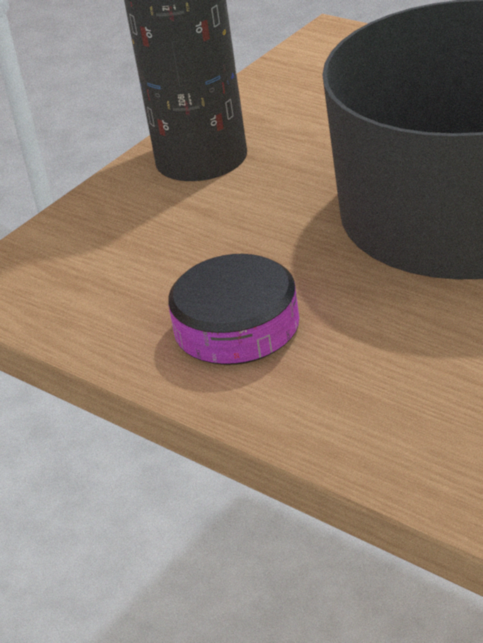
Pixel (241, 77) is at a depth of 119.4 centimetres.
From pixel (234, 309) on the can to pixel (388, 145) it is 14.7 centimetres.
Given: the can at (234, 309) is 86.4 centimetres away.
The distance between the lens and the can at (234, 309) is 86.4 centimetres.
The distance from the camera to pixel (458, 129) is 106 centimetres.
